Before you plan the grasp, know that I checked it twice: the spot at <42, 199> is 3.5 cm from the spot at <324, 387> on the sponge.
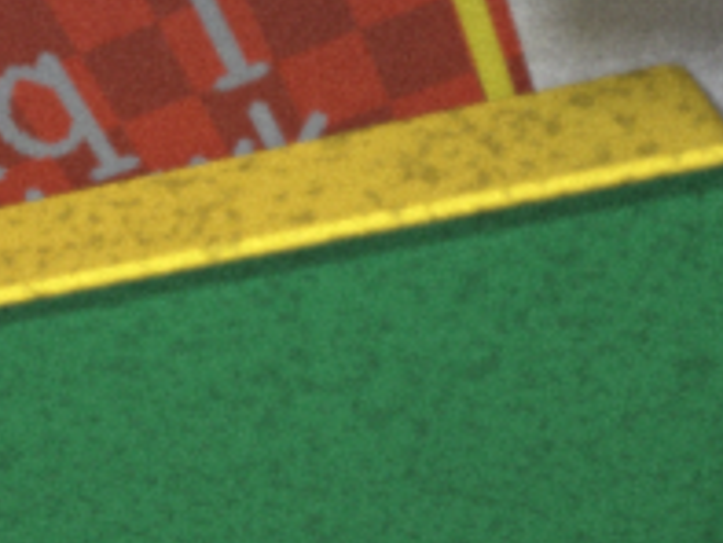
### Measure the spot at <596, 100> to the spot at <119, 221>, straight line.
Approx. 4.4 cm.

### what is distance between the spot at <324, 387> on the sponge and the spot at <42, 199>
3.5 cm.

